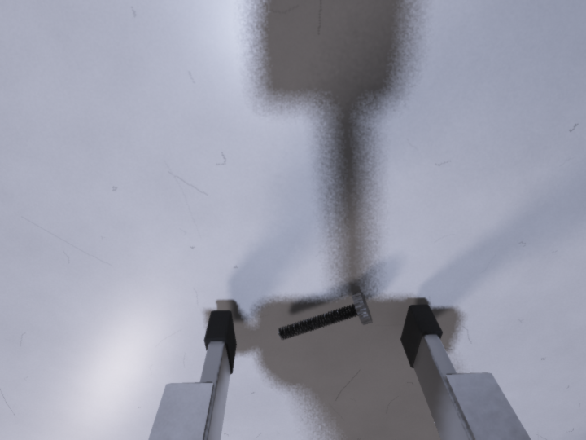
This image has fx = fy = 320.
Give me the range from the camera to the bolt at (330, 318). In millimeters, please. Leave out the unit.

142

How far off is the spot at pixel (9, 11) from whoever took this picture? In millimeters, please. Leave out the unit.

94

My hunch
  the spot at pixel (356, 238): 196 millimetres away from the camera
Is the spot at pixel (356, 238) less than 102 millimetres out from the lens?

no

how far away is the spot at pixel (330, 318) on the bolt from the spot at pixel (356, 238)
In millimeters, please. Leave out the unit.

39

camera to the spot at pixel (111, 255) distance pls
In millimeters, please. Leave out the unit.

137

